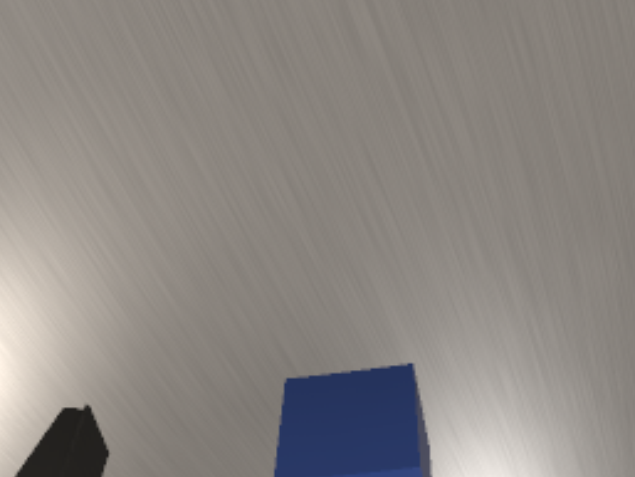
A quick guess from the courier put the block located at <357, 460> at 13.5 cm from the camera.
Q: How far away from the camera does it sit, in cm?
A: Along the camera's viewing axis, the block located at <357, 460> is 11.3 cm out.
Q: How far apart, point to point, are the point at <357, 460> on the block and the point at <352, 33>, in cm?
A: Going straight from the point at <357, 460> on the block to the point at <352, 33> covers 6.6 cm.
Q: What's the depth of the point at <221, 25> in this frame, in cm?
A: The point at <221, 25> sits 9.6 cm from the camera.
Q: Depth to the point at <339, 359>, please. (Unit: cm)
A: The distance from the camera to the point at <339, 359> is 12.9 cm.
